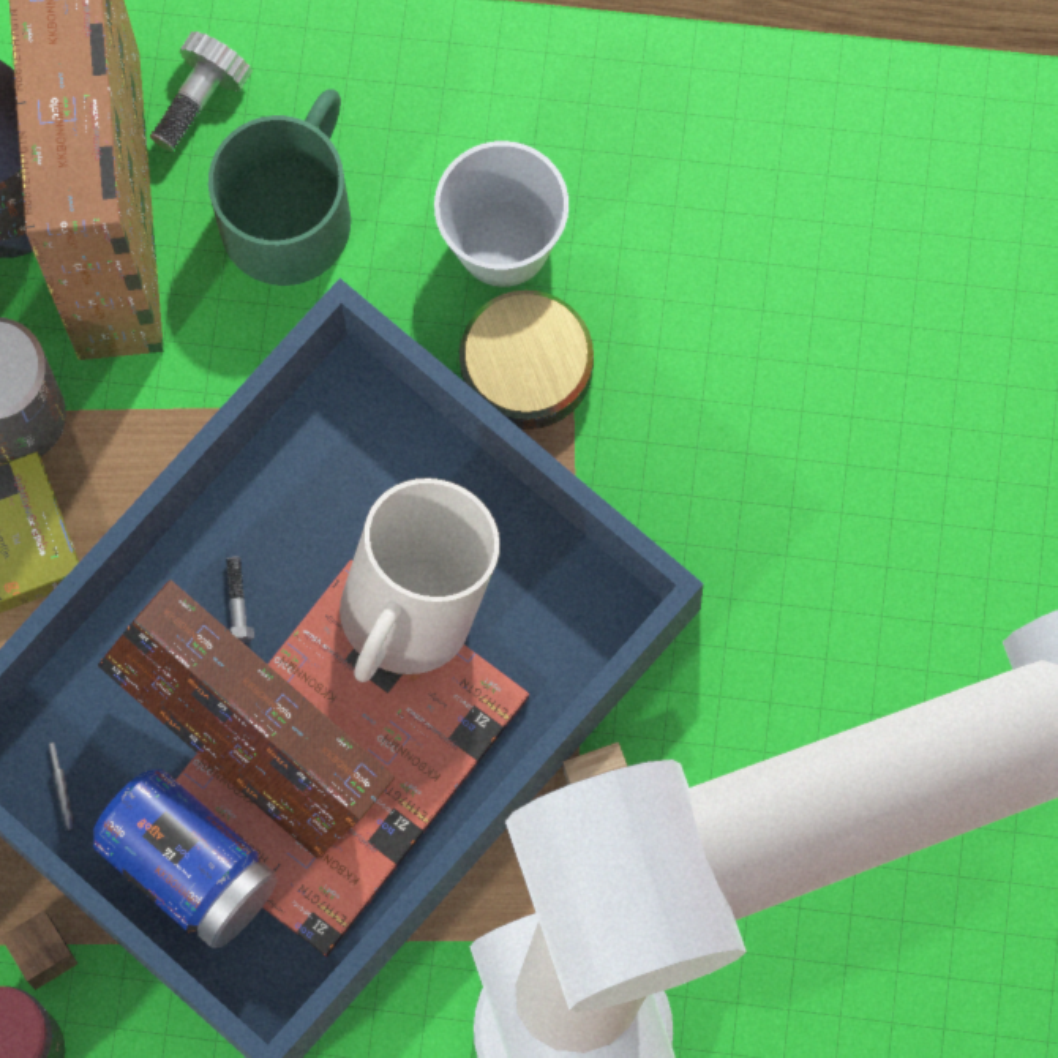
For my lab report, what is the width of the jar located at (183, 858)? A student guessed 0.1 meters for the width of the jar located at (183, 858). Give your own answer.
0.06 meters
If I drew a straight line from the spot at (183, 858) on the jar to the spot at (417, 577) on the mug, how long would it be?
0.24 meters
